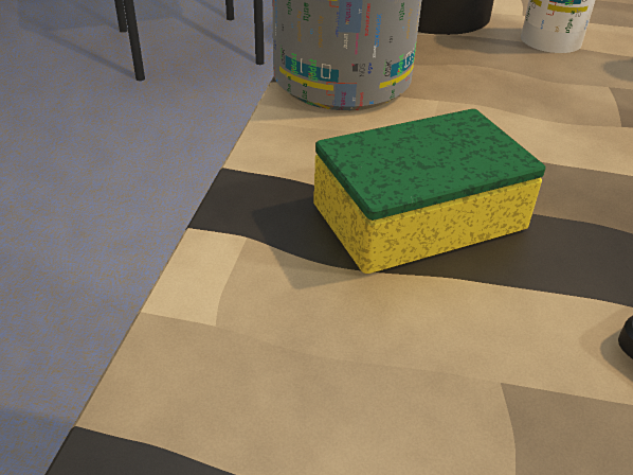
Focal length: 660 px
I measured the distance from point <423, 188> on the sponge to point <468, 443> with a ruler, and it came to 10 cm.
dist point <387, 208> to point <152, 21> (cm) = 222
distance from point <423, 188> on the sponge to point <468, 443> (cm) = 10
